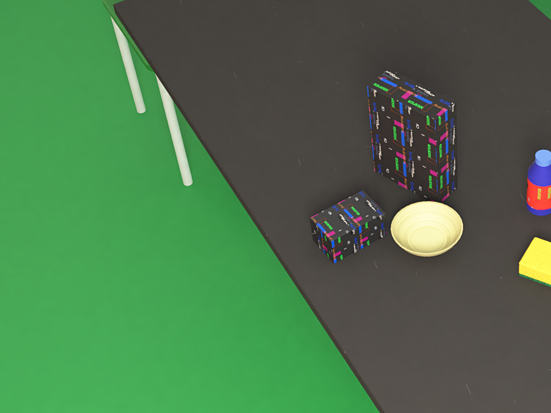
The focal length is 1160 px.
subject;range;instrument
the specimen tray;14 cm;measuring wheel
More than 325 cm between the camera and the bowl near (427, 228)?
nope
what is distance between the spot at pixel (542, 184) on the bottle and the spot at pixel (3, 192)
192 cm
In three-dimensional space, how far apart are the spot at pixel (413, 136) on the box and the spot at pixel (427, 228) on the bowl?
18 cm
